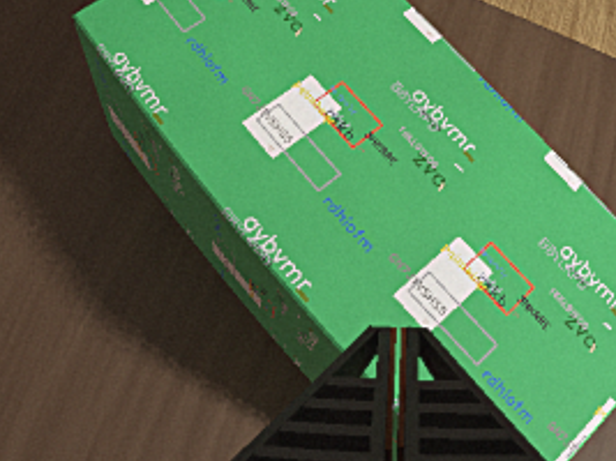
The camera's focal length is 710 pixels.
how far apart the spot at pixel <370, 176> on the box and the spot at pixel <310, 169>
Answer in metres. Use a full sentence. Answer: The spot at pixel <370, 176> on the box and the spot at pixel <310, 169> are 0.015 m apart.
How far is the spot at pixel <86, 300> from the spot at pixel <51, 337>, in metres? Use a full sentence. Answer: The distance from the spot at pixel <86, 300> to the spot at pixel <51, 337> is 0.018 m.
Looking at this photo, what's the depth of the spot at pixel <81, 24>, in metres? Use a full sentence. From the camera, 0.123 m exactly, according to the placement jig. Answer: The camera sees the spot at pixel <81, 24> at a depth of 0.123 m.
